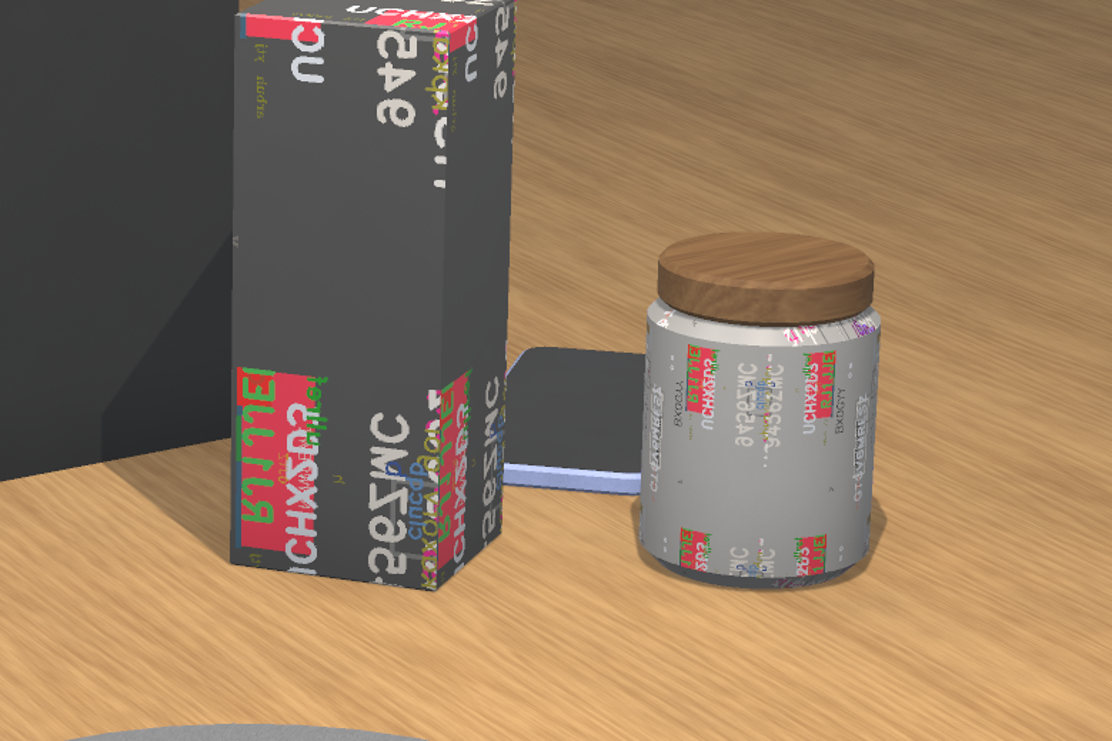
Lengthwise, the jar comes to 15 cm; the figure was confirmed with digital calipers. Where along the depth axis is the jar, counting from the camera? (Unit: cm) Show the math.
Real span ≈ 15.0 cm (from the question)
Opposite edges: (752, 587), (767, 232)
Span in pixels = √((767 - 752)² + (587 - 232)²) = 355 px
Focal length ≈ 4440 px
Depth = focal length × real span / span in pixels = 4440 × 15.0 / 355 = 187.6 cm
